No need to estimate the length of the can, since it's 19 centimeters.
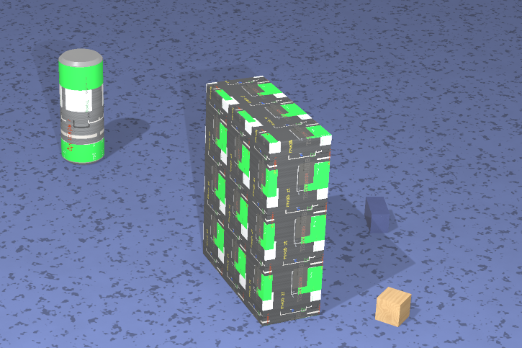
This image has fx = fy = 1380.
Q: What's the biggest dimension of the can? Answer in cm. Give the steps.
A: Real size ≈ 19.0 cm (given)
There's nothing to calculate: the length is 19.0 cm.
